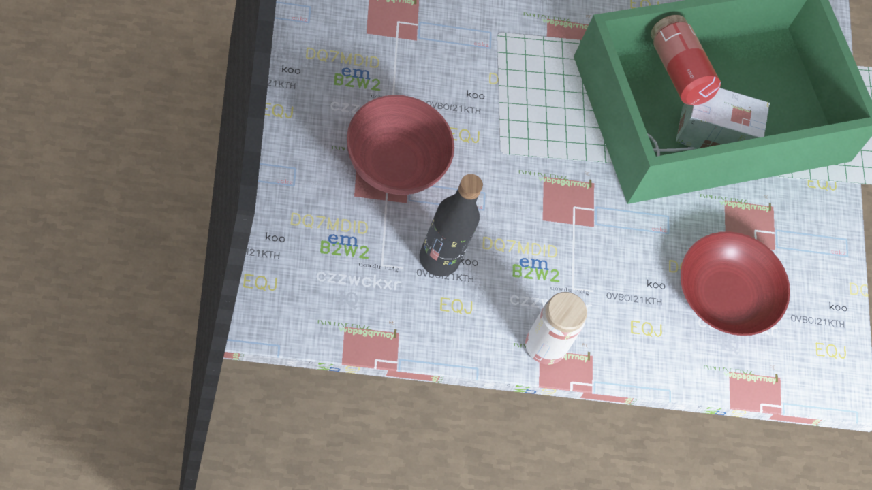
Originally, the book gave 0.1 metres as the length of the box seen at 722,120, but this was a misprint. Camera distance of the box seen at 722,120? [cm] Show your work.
True span ~ 12.9 cm
Opposite edges: (681, 113), (765, 129)
Apparent span = sqrt((765 - 681)**2 + (129 - 113)**2) = 86 px
Focal length ~ 1850 px
Distance = focal length * true span / apparent span = 1850 * 12.9 / 86 = 277.5 cm
